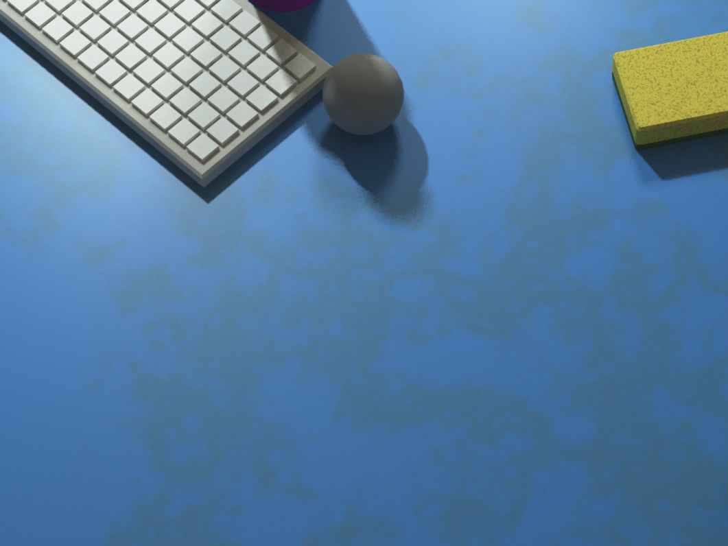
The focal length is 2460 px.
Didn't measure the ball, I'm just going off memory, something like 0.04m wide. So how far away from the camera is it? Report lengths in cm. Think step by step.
Physical span ≈ 5.6 cm
Edges: (322, 94), (403, 94)
Apparent span = 403 − 322 = 81 px
Distance = focal length × physical span / apparent span = 2460 × 5.6 / 81 = 170.1 cm
